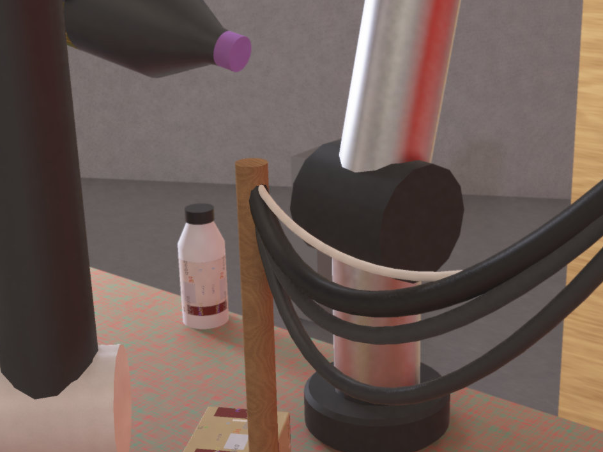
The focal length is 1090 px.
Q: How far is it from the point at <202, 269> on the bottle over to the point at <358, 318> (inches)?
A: Estimated: 10.9 inches.
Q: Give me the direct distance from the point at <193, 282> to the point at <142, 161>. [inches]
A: About 143.9 inches.
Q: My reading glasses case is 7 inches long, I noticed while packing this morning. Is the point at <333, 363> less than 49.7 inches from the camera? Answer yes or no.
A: yes
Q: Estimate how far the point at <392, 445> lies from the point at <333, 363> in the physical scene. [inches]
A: 4.5 inches or so.
